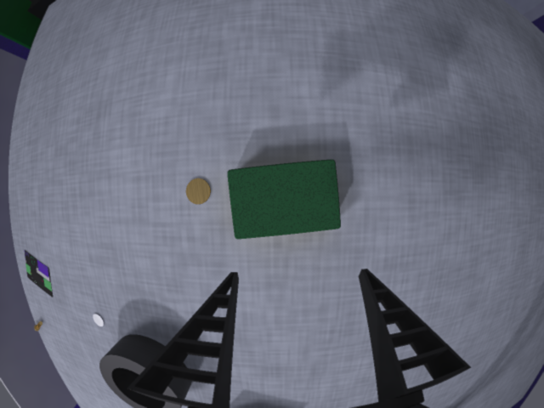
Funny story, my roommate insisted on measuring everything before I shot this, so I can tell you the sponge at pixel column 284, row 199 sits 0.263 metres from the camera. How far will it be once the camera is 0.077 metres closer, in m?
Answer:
0.186 metres
